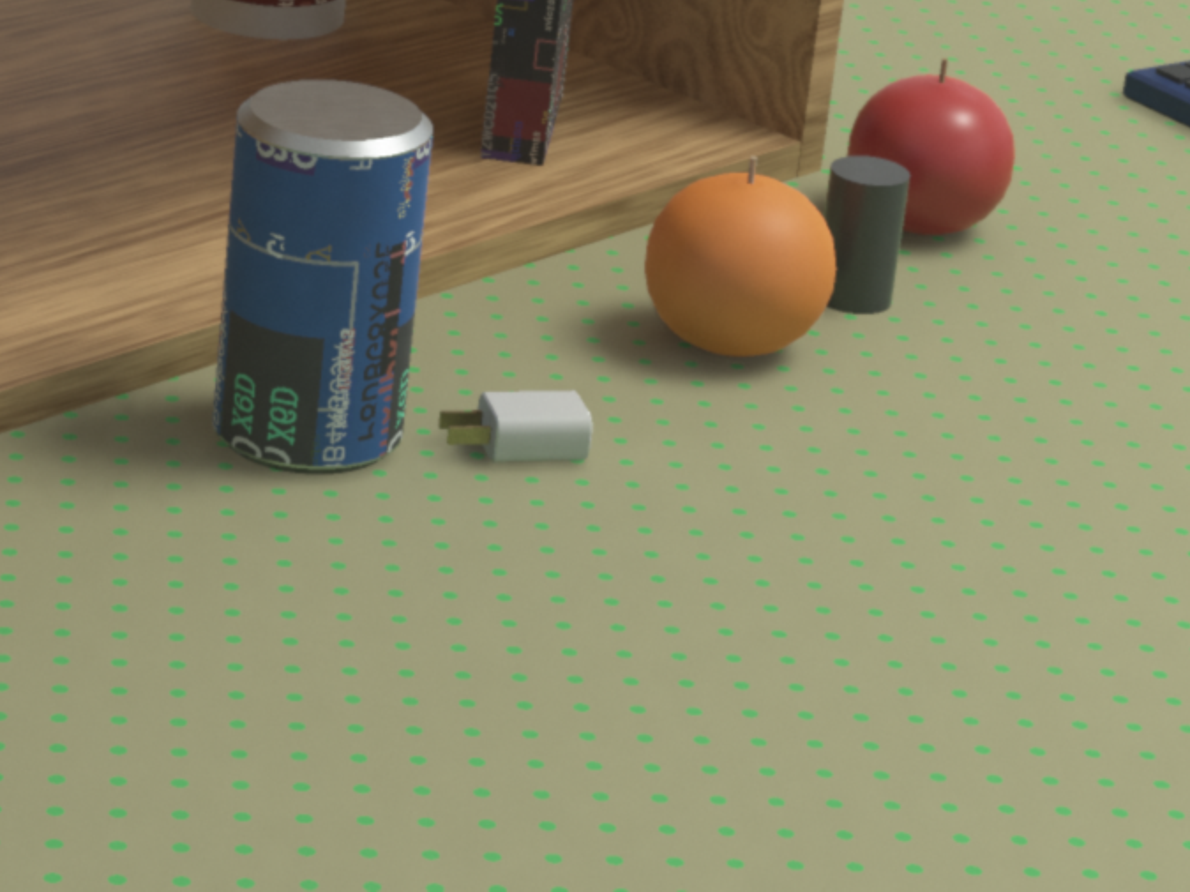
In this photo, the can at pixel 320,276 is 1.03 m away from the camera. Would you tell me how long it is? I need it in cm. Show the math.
Distance from the camera ~ 103.0 cm, as given
Opposite edges: (303, 471), (338, 82)
Size in the image = sqrt((338 - 303)**2 + (471 - 82)**2) = 391 px
Focal length ~ 3820 px
True size = distance from the camera * size in the image / focal length = 103.0 * 391 / 3820 = 10.5 cm
